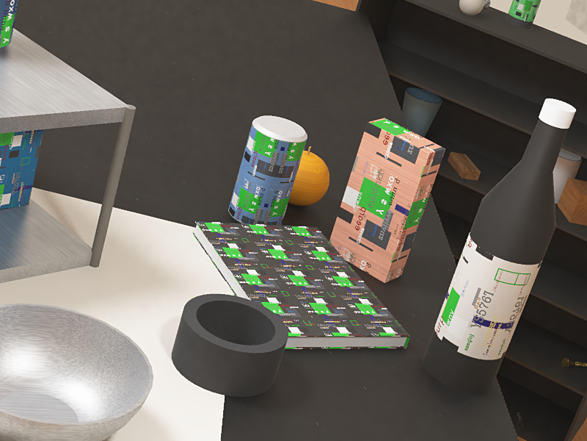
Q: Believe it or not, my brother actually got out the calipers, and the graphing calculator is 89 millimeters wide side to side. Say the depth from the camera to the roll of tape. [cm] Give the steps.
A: True span ≈ 9.7 cm
Opposite edges: (178, 331), (280, 359)
Span in the image = √((280 − 178)² + (359 − 331)²) = 106 px
Focal length ≈ 1230 px
Depth = focal length × true span / span in the image = 1230 × 9.7 / 106 = 112.6 cm
